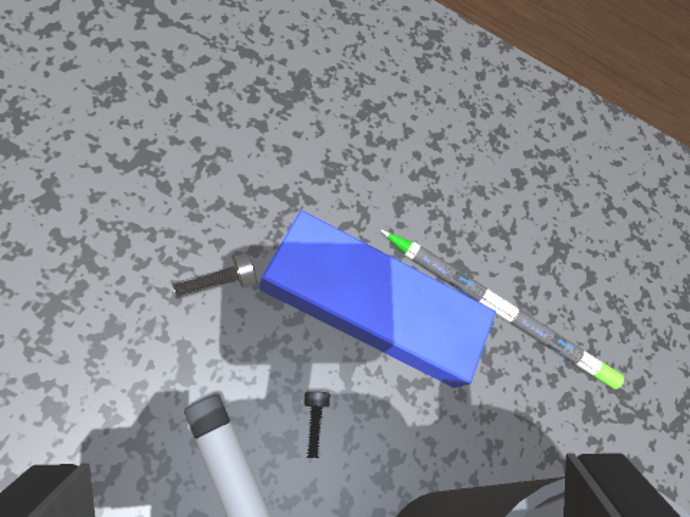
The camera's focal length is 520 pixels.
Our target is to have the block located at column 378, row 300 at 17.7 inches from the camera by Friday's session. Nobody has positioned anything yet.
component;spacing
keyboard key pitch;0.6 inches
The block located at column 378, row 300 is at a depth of 9.4 inches.
